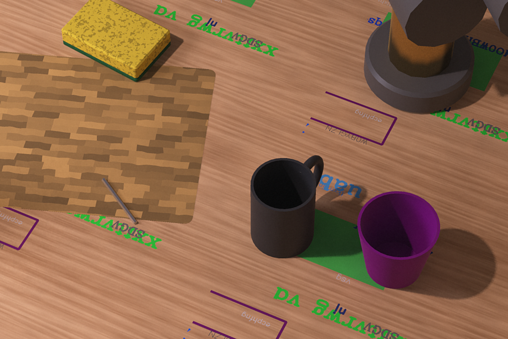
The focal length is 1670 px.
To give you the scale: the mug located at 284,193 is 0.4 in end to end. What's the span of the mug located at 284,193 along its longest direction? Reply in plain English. Roughly 0.4 feet. The 0.4 in figure must have the wrong number or unit.
